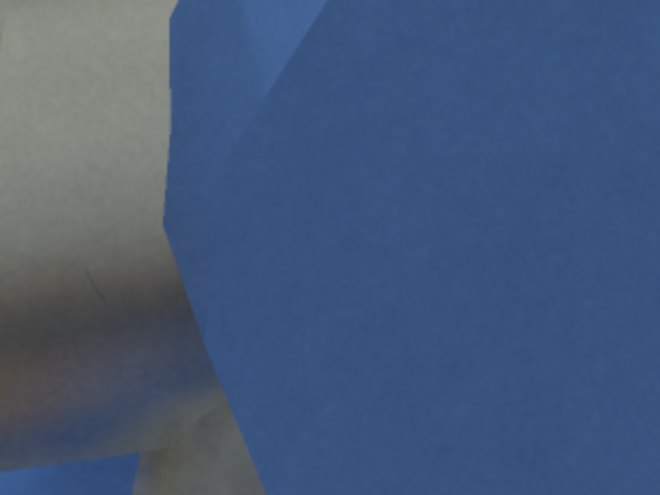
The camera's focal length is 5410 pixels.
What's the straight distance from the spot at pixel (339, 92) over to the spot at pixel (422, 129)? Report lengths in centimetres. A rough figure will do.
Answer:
1 centimetre
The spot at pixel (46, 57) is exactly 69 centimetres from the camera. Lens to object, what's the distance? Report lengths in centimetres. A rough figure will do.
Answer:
69 centimetres
